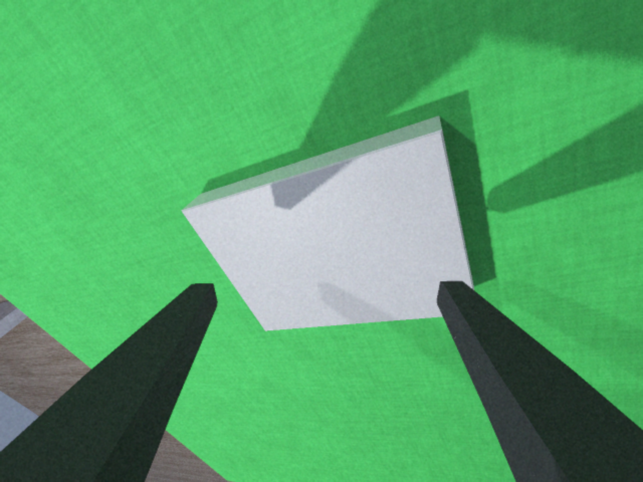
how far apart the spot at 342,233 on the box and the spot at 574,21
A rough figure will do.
12 cm
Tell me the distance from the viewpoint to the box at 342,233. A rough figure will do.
16 cm
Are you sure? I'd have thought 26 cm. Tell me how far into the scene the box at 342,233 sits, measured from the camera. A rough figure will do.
16 cm
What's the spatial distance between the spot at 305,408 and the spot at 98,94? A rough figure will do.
32 cm
